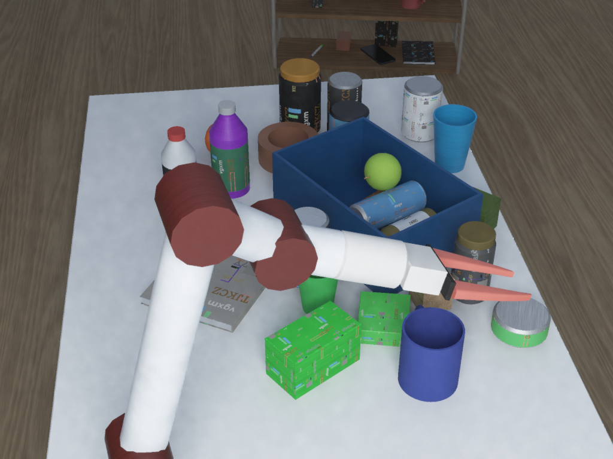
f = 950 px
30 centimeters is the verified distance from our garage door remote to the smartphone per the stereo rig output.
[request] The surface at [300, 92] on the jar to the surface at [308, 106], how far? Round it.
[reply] Measured point to point, the surface at [300, 92] on the jar and the surface at [308, 106] are 4 centimeters apart.
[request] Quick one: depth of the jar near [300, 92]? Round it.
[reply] Along the camera's viewing axis, the jar near [300, 92] is 180 centimeters out.
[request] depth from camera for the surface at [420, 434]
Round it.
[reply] The range from the camera to the surface at [420, 434] is 127 centimeters.
